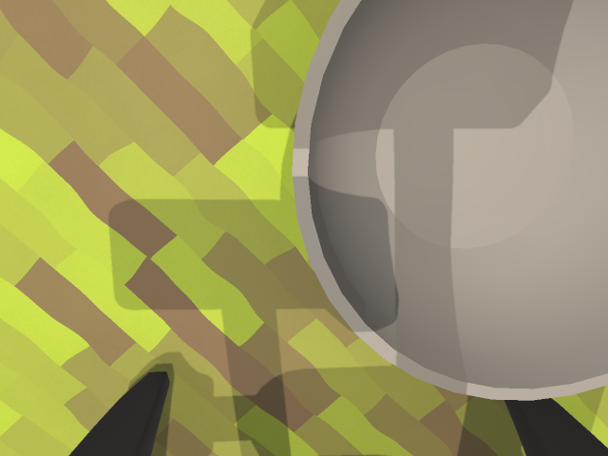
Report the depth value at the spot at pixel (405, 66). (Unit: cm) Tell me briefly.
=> It's roughly 10.8cm from the lens.
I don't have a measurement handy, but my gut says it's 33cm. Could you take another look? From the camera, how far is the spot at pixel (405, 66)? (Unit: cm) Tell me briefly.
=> I'd say 10.8cm.
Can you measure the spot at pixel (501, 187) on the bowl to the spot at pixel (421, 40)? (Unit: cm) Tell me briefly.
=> Roughly 4.7cm.
